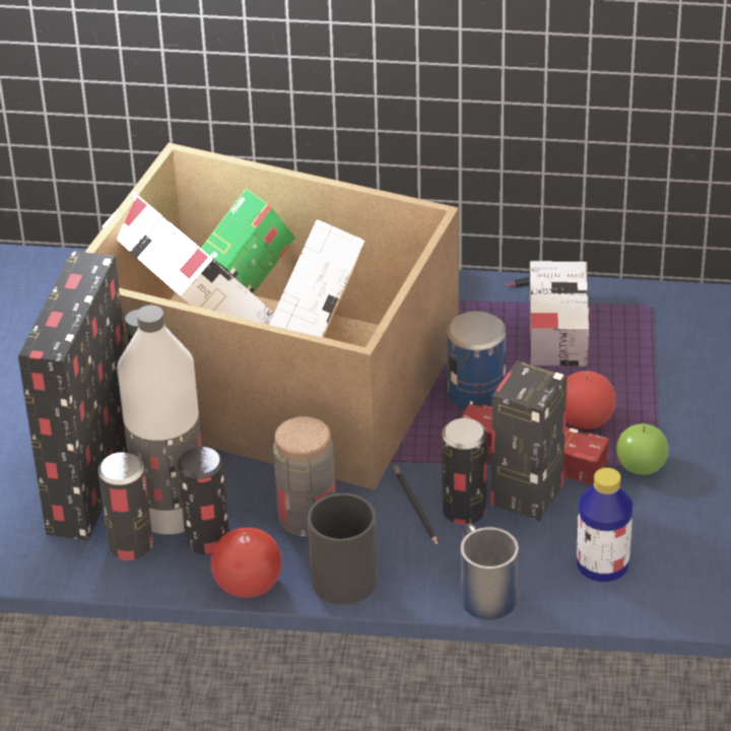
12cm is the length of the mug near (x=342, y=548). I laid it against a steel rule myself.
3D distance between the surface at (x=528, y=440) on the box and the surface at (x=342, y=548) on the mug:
24cm
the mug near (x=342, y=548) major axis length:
12cm
